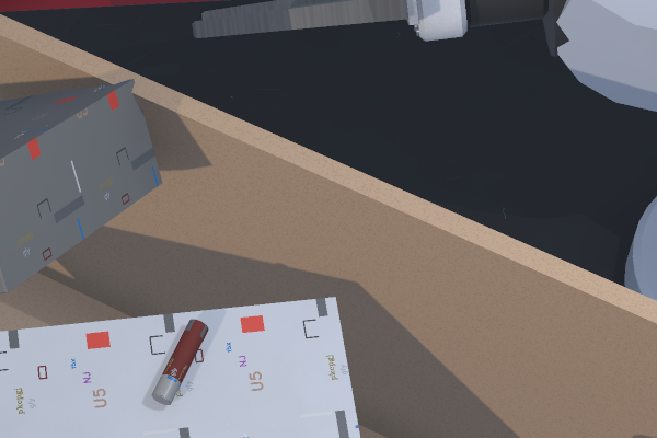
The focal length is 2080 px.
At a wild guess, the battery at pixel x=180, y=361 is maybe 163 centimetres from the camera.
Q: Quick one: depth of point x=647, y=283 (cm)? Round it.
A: 120 centimetres
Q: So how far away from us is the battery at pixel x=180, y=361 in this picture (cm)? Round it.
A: 101 centimetres
